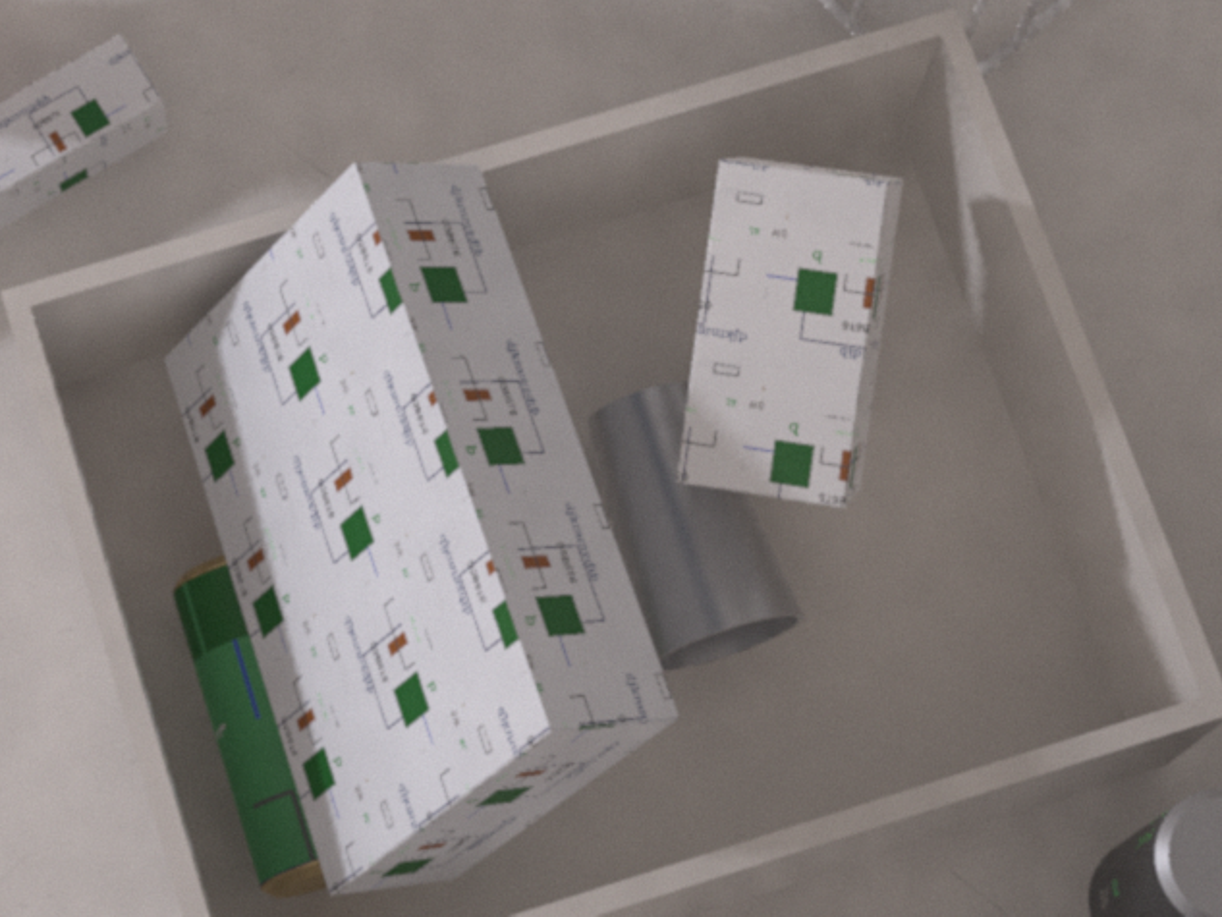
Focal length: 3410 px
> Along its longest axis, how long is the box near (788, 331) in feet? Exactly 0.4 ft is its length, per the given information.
0.4 ft
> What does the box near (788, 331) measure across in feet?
approx. 0.2 ft
